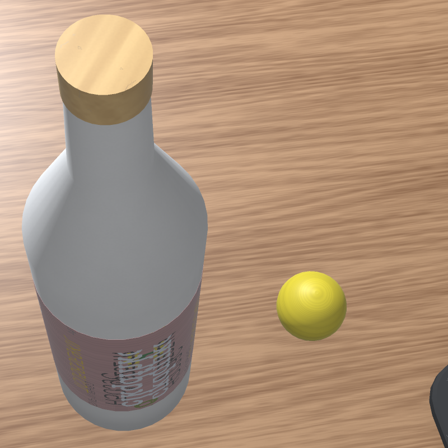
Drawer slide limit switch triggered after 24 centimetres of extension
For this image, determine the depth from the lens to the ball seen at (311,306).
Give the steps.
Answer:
Actual span ~ 3.9 cm
Edge pixels: (276, 306), (346, 306)
Span in pixels = 346 - 276 = 70 px
Focal length ~ 1000 px
Distance from the camera = focal length * actual span / span in pixels = 1000 * 3.9 / 70 = 55.7 cm
